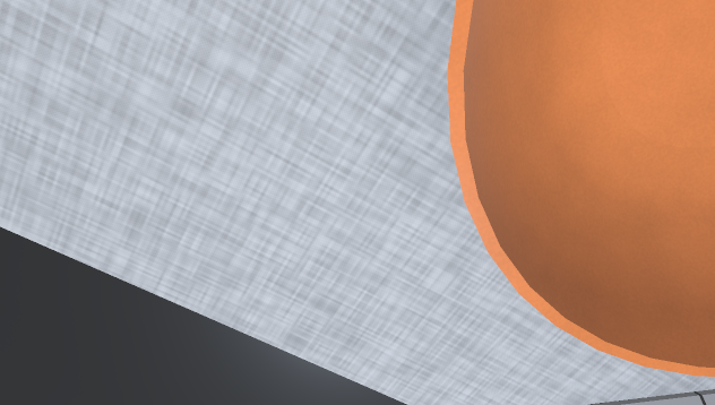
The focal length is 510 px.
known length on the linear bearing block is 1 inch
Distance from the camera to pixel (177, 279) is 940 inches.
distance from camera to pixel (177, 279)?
About 6.8 inches, going by the photo. Is 940 inches a typo?
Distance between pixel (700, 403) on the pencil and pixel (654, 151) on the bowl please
4.2 inches
